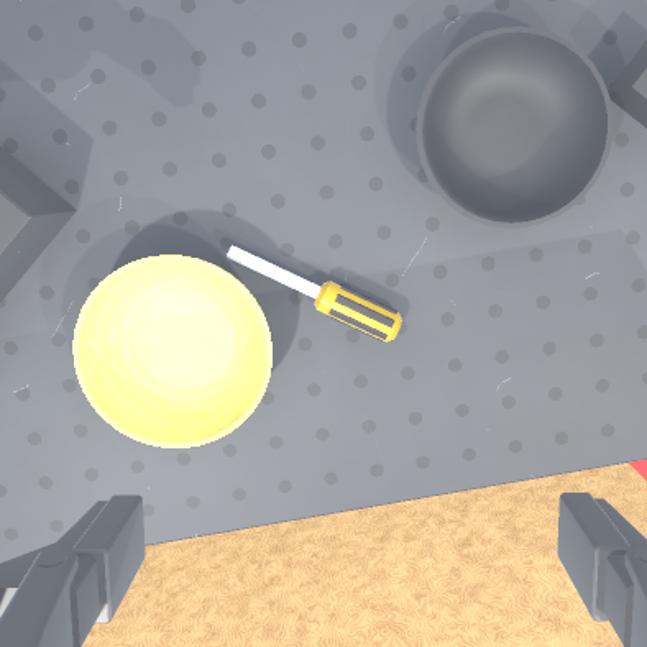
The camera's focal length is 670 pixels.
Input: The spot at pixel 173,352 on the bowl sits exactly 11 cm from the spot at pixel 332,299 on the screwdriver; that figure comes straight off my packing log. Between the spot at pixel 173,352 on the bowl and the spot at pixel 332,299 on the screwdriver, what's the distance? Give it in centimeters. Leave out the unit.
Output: 11
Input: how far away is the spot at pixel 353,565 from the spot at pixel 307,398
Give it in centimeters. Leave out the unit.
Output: 59.4
